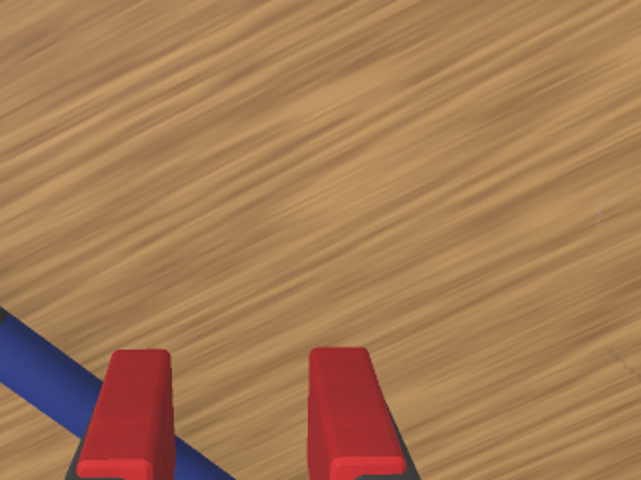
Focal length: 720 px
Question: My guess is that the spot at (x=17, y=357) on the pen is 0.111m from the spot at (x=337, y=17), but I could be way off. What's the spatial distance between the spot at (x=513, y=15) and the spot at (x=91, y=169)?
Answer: Around 0.055m, point to point.

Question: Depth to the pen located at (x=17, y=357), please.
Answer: That's 0.087m.

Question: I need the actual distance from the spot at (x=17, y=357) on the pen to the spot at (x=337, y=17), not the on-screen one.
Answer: approx 0.058m

